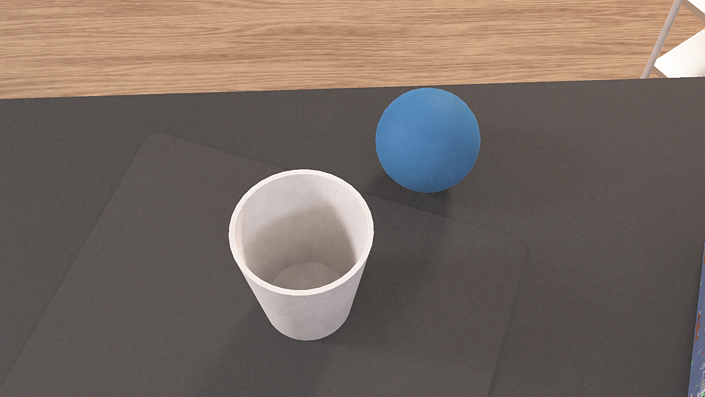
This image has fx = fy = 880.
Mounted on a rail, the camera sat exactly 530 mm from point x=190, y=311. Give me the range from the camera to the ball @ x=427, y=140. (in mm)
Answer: Approximately 526 mm
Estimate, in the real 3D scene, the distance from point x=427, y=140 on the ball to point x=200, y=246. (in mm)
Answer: Approximately 158 mm
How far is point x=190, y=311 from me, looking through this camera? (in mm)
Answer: 530 mm
